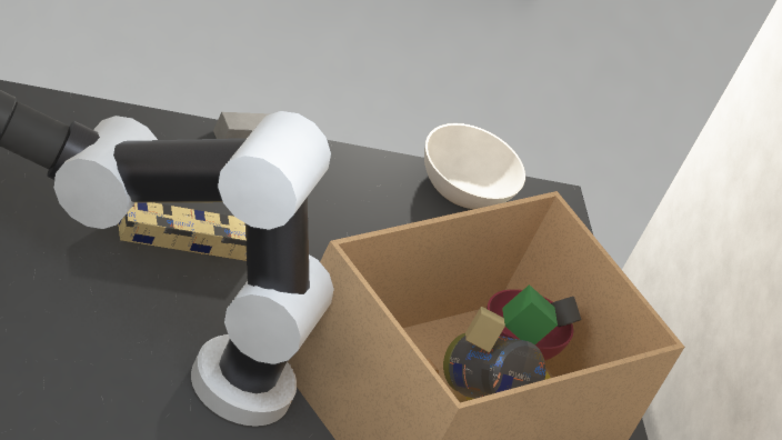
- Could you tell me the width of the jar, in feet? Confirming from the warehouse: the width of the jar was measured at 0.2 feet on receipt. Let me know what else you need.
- 0.2 feet.
